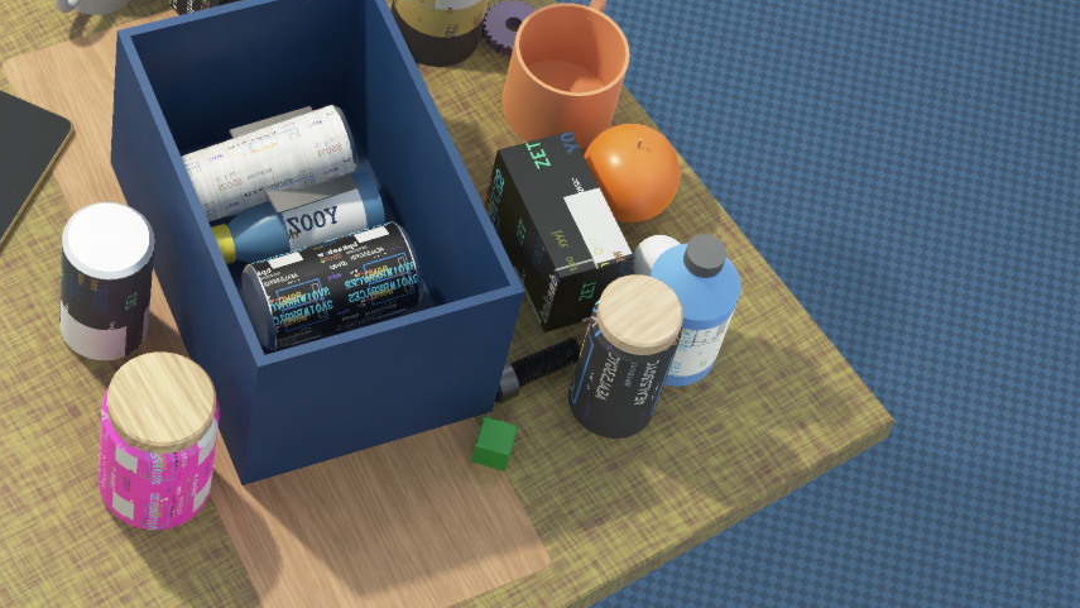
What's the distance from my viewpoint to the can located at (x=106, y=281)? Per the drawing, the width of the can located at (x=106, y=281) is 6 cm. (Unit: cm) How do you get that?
Actual size ≈ 6.0 cm, as given
Edges: (61, 279), (151, 283)
Apparent size = √((151 - 61)² + (283 - 279)²) = 90 px
Focal length ≈ 3000 px
Depth = focal length · actual size / apparent size = 3000 · 6.0 / 90 = 200.0 cm
